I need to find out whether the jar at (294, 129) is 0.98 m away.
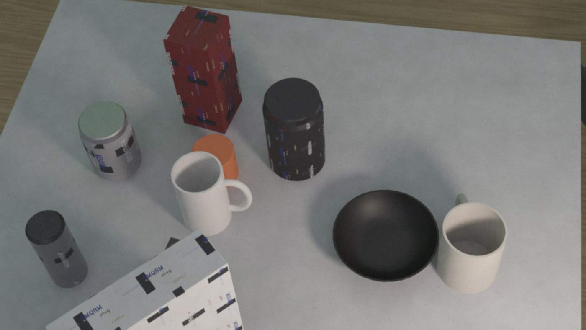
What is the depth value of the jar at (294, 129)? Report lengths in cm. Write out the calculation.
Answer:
Actual size ≈ 8.4 cm
Endpoints: (265, 133), (323, 125)
Size in the image = √((323 − 265)² + (133 − 125)²) = 59 px
Focal length ≈ 900 px
Depth = focal length × actual size ÷ size in the image = 900 × 8.4 ÷ 59 = 128.1 cm
